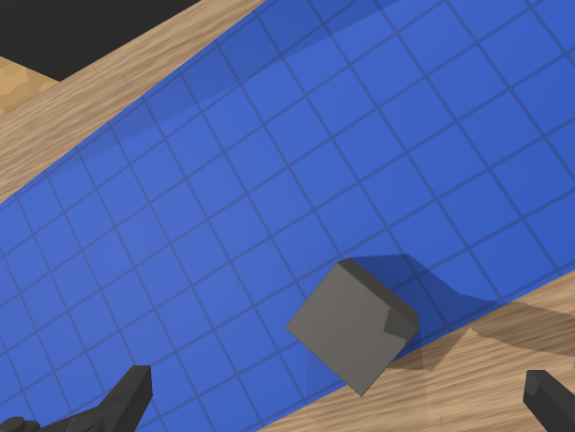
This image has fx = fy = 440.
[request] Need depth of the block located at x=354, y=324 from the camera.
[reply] 195 mm
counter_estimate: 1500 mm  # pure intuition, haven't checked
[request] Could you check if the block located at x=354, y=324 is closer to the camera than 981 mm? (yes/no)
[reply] yes
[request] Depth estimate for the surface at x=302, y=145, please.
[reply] 252 mm
